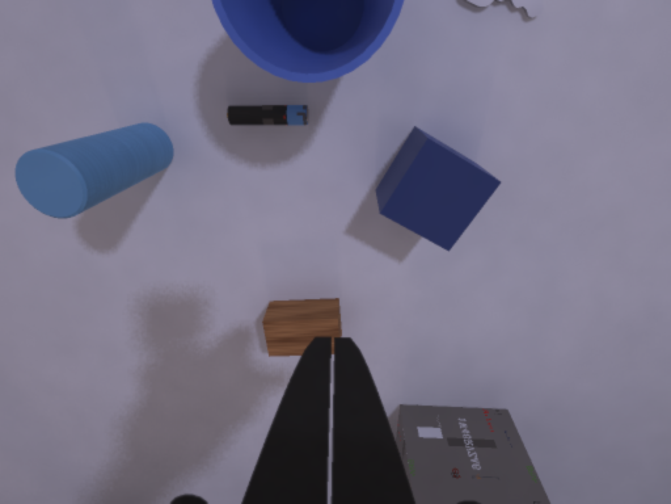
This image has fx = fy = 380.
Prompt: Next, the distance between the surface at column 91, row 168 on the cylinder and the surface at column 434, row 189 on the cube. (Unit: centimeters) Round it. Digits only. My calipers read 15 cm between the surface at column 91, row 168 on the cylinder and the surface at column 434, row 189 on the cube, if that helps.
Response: 15

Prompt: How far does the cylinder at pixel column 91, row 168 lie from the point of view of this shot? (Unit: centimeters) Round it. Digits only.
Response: 15

